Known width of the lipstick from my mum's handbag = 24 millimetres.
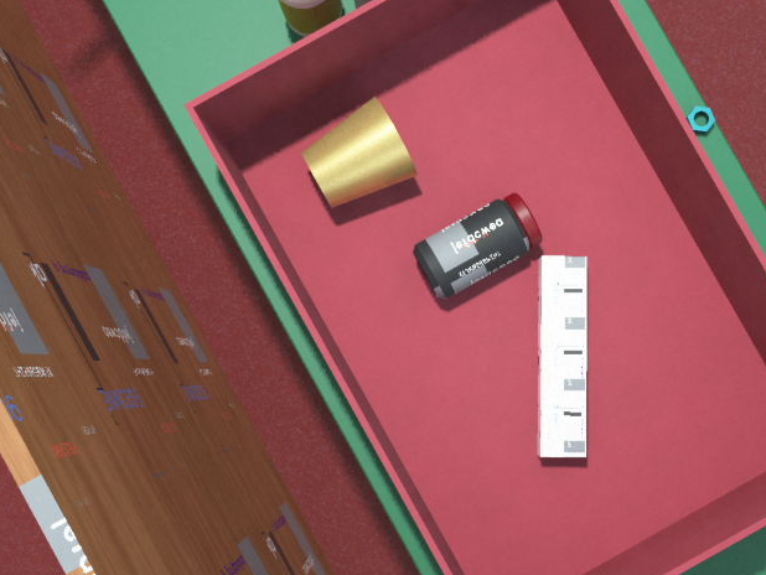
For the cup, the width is 94 millimetres.
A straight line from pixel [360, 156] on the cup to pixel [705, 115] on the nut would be 379 millimetres long.
